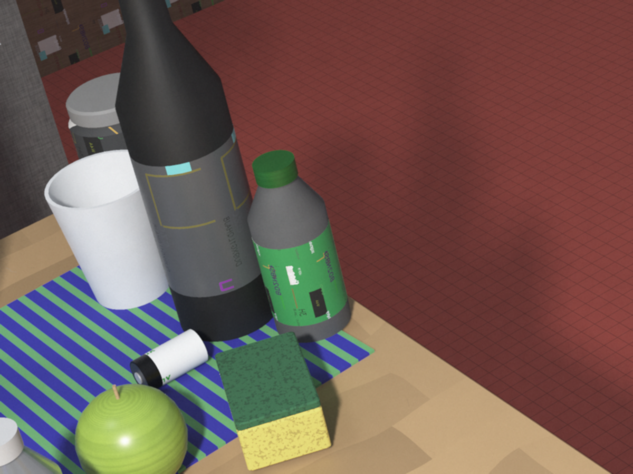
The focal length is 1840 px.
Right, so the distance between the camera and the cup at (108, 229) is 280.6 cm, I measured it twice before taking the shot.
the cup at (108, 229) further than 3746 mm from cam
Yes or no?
no
